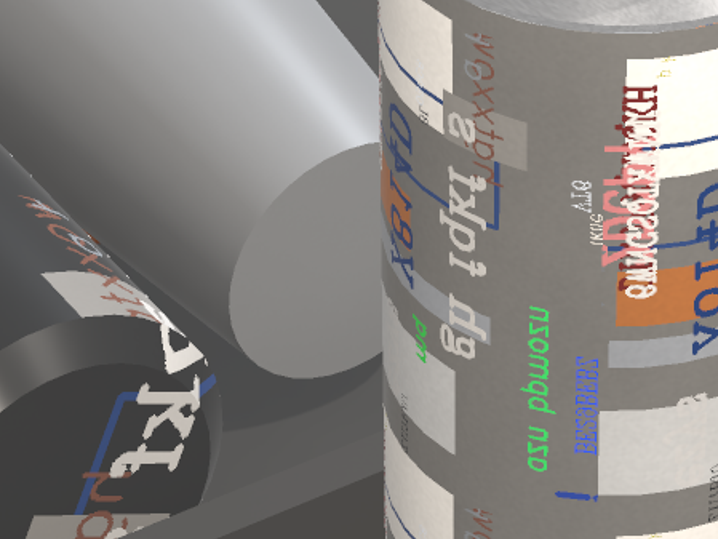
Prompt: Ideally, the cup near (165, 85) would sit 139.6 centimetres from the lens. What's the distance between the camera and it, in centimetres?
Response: 98.7

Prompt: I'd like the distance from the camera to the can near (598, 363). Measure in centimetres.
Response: 60.1

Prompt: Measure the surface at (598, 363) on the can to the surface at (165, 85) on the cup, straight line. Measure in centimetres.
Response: 39.4

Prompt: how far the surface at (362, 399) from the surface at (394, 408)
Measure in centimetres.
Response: 38.5

